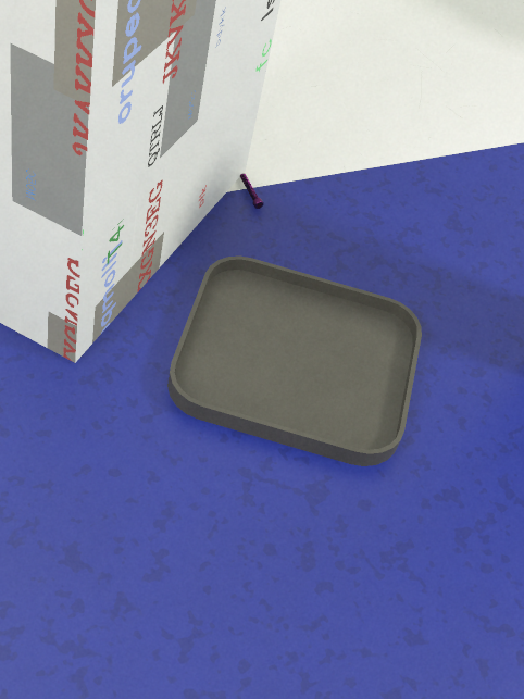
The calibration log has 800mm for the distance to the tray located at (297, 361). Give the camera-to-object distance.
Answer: 800mm
